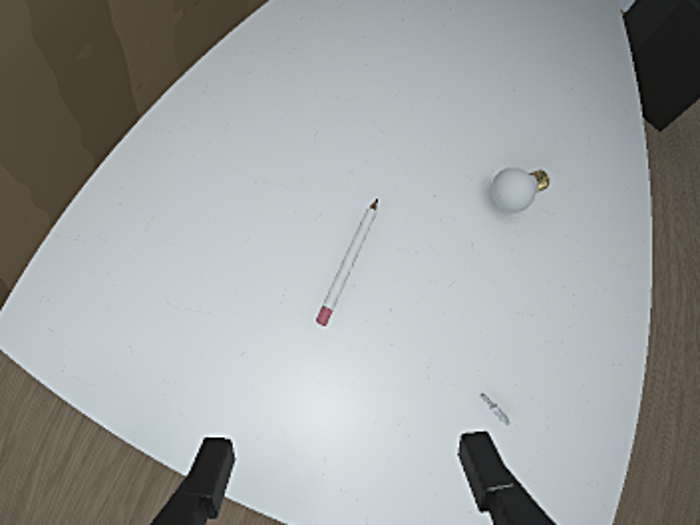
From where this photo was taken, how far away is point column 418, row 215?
0.44 meters.
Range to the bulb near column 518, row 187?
0.43 meters.
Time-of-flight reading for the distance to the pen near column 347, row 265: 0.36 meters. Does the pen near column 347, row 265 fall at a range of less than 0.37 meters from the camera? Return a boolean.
True
